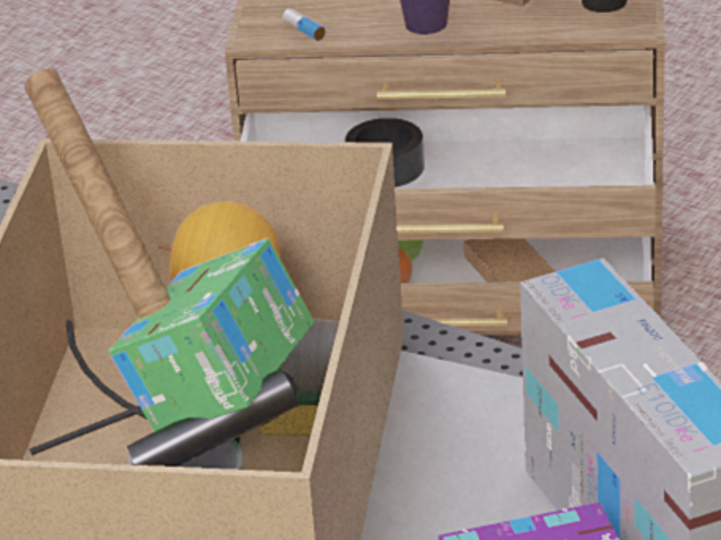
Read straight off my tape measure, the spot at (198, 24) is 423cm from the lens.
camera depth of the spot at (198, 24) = 423cm
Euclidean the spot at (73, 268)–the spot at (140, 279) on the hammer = 28cm
